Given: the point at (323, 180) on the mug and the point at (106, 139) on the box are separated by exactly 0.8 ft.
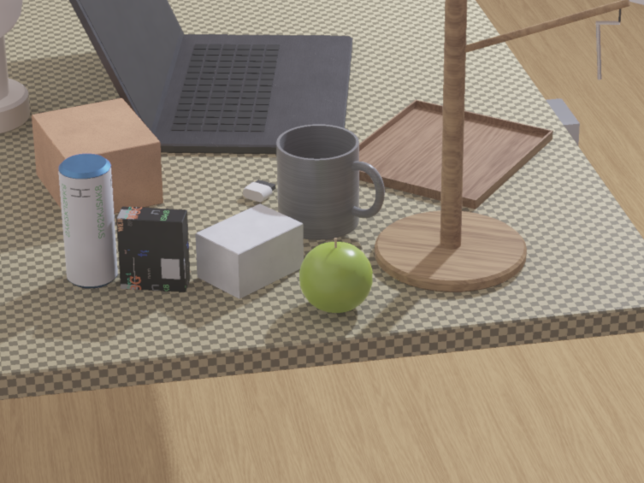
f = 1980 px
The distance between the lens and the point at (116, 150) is 6.7 ft.
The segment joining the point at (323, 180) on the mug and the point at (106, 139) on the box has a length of 0.8 ft.
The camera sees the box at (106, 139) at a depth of 6.8 ft.
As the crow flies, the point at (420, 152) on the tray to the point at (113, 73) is 1.1 ft.
